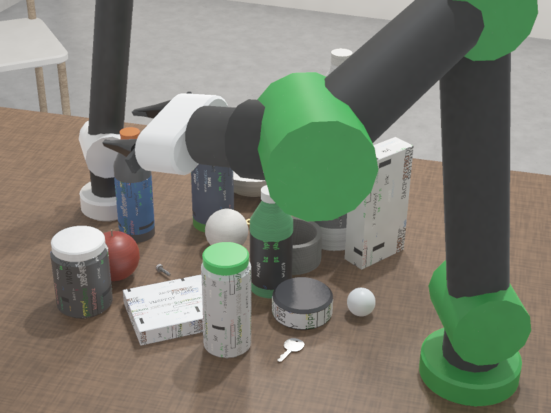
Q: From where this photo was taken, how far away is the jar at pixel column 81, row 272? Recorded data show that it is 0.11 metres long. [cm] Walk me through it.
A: Actual size = 11.0 cm, as given
Endpoints: (75, 226), (87, 317)
Apparent size = sqrt((87 - 75)**2 + (317 - 226)**2) = 92 px
Focal length ~ 950 px
Depth = focal length * actual size / apparent size = 950 * 11.0 / 92 = 113.6 cm
